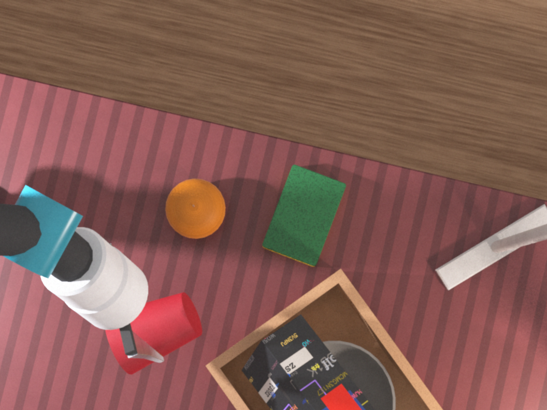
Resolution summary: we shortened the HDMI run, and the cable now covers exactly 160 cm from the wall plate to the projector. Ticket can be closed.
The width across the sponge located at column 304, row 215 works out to 7 cm.
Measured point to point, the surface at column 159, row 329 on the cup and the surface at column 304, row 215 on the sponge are 28 cm apart.
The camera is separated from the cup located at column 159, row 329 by 136 cm.
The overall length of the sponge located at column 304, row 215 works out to 11 cm.
